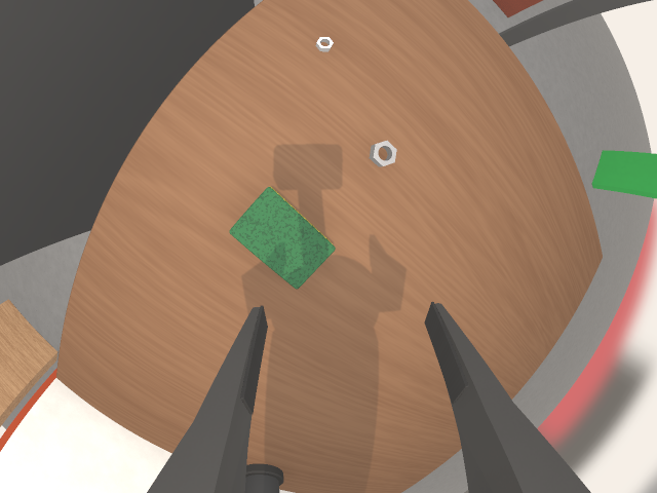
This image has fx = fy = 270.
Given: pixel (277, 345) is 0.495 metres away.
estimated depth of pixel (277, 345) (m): 0.495
